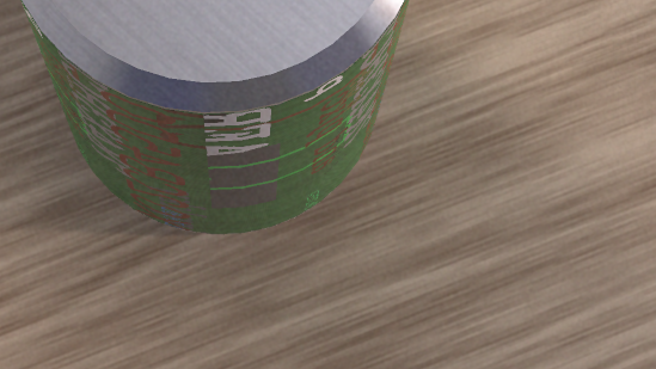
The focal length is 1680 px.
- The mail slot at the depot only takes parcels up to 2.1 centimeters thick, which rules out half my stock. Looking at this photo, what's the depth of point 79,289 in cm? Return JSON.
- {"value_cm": 38.1}
